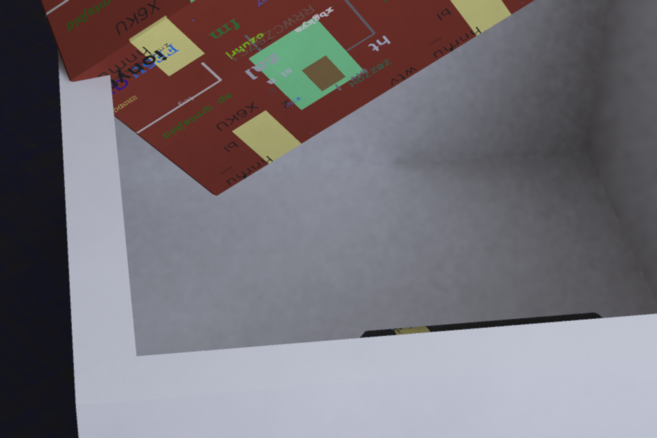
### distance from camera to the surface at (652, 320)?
Depth: 385 mm.

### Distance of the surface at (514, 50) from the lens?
About 765 mm.

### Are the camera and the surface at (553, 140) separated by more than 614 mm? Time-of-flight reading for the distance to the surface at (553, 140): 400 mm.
no

